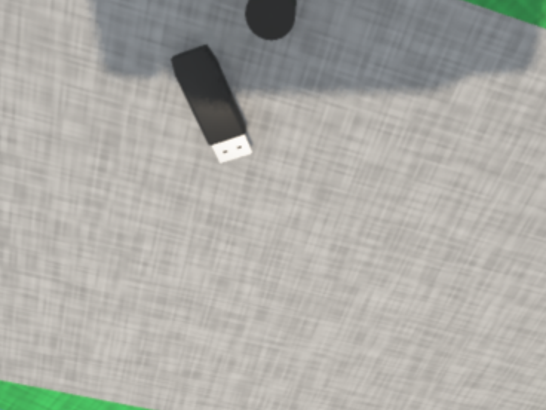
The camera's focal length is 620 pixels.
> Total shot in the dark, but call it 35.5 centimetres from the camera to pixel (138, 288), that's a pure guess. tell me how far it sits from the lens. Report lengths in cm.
30.2 centimetres
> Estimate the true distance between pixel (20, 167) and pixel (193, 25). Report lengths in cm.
9.9 centimetres
